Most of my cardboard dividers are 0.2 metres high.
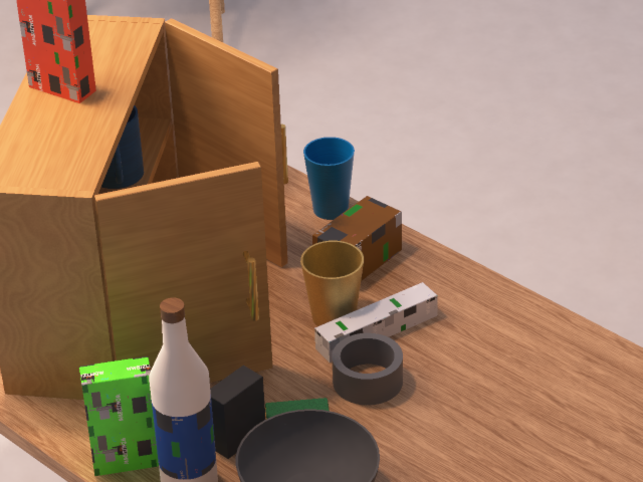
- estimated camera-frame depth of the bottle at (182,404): 2.3 metres
